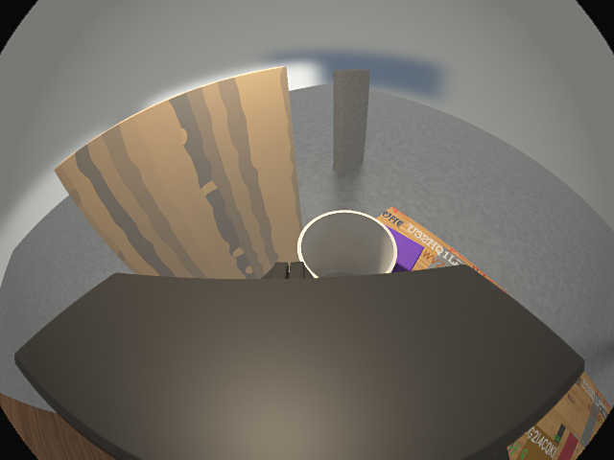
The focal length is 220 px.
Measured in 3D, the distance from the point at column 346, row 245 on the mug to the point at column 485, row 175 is 2.513 m.
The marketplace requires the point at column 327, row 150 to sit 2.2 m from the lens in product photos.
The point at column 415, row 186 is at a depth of 1.655 m.
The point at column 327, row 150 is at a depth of 2.102 m.
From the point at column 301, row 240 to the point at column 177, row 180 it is 0.365 m.
